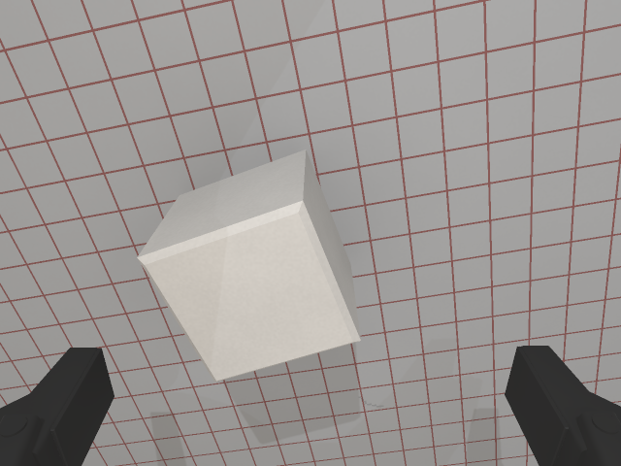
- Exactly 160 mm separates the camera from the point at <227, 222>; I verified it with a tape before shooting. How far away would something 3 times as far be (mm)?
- 480 mm.
